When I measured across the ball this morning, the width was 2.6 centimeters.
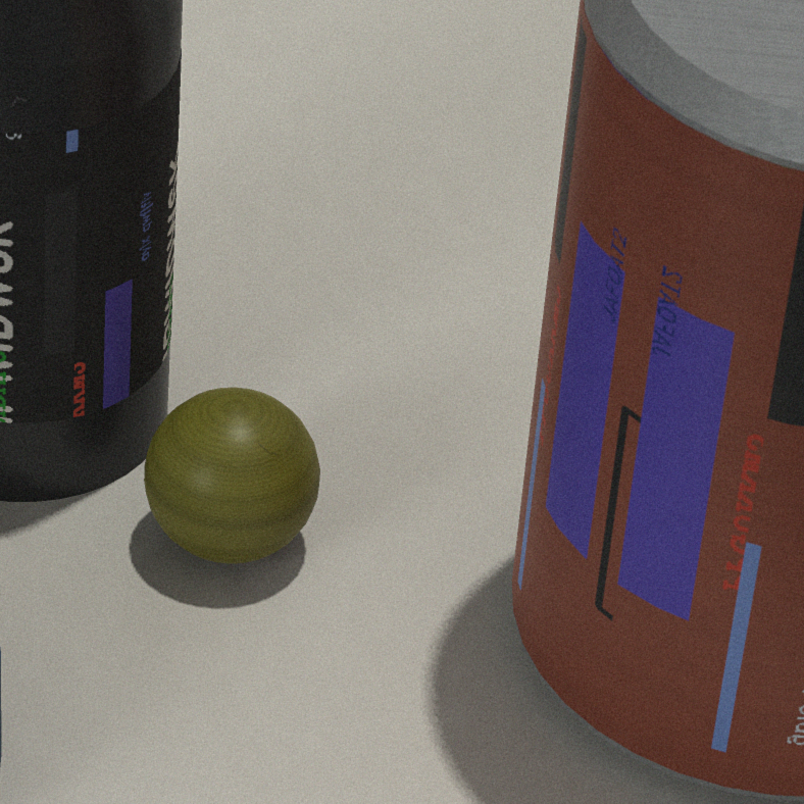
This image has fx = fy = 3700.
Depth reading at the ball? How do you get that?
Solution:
True size ≈ 2.6 cm, as given
Opposite edges: (170, 537), (294, 413)
Apparent size = √((294 − 170)² + (537 − 413)²) = 175 px
Distance from the camera = focal length × true size / apparent size = 3700 × 2.6 / 175 = 55.0 cm
